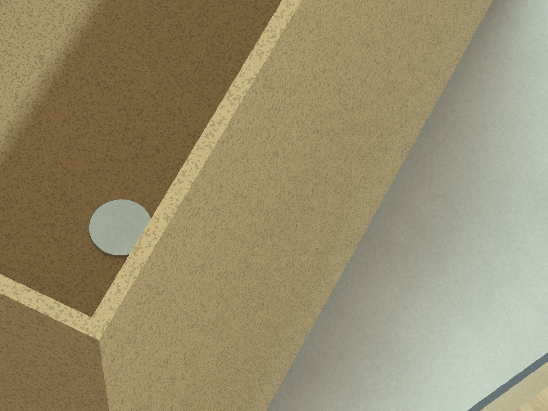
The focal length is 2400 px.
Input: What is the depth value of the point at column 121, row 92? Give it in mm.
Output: 824
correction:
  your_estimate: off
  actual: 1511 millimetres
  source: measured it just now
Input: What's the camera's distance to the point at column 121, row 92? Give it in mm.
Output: 1511
